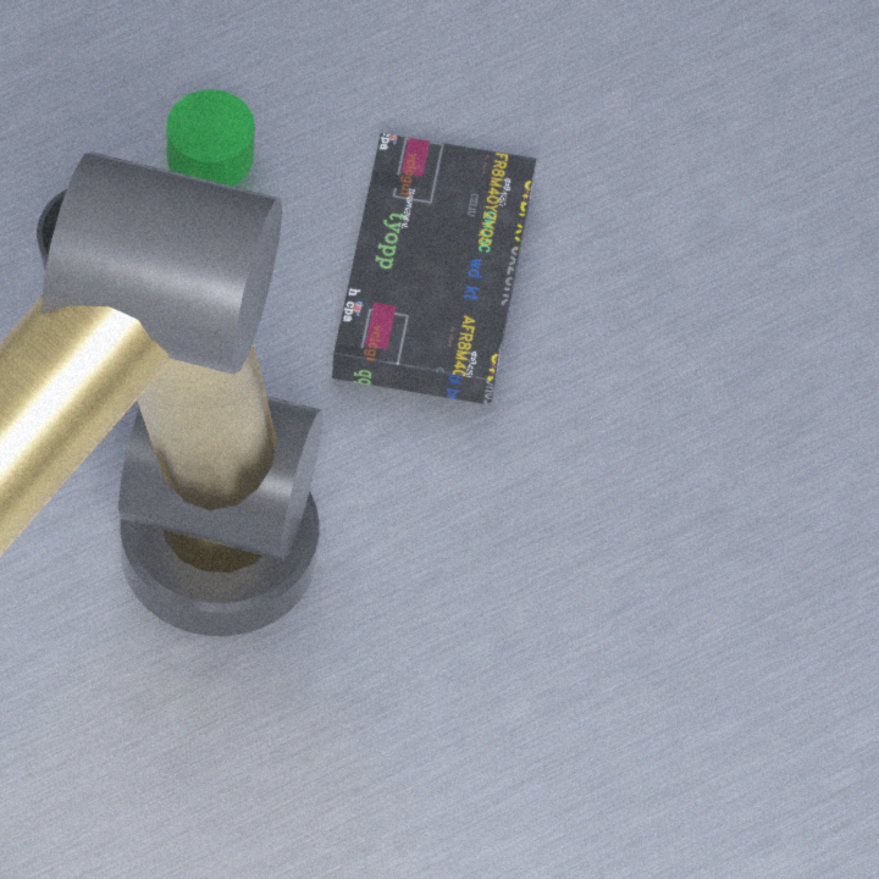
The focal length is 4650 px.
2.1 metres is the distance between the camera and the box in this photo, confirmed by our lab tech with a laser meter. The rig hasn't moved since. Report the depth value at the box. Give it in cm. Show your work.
Depth: about 210.0 cm (from the question)
There's nothing to calculate: the depth is 210.0 cm.
